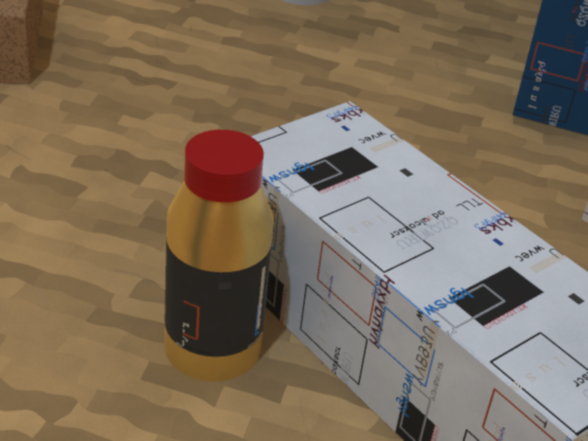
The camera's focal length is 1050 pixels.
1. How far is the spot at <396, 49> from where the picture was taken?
Around 68.9 centimetres.
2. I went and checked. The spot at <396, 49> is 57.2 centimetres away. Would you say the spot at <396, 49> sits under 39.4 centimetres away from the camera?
No.
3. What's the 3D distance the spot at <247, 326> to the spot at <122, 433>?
Around 5.5 centimetres.
